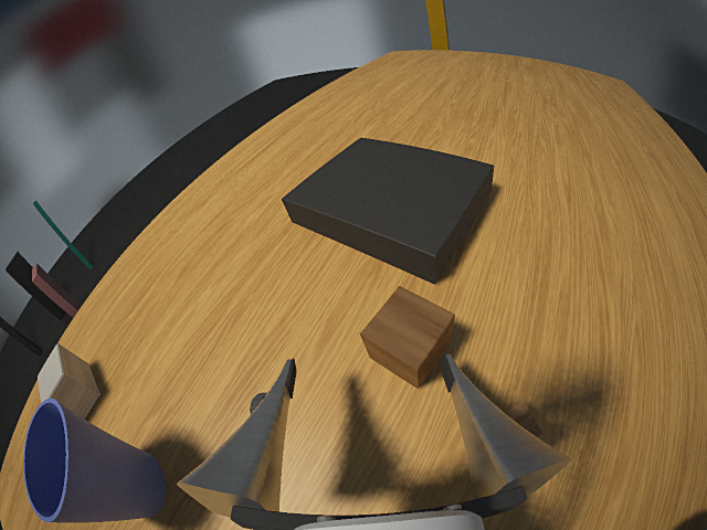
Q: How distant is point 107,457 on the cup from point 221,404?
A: 9.2 centimeters
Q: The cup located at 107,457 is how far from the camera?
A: 9.6 centimeters
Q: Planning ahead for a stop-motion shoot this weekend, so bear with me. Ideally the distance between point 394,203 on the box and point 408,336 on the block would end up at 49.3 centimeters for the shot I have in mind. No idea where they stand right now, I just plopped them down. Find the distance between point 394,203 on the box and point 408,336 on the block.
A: 11.4 centimeters
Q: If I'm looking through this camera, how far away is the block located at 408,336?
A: 14.2 centimeters
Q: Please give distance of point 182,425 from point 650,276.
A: 39.5 centimeters
